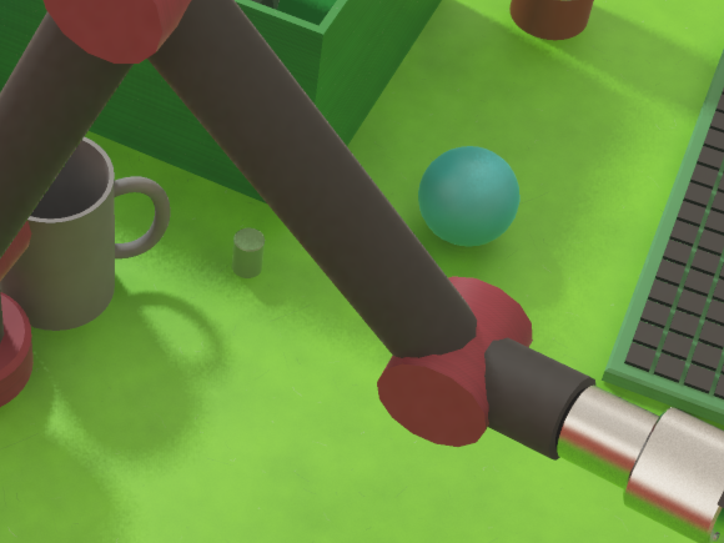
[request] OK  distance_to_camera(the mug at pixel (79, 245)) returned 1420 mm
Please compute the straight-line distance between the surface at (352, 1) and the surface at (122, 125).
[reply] Approximately 281 mm.
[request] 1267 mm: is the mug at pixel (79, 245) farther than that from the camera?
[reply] Yes.
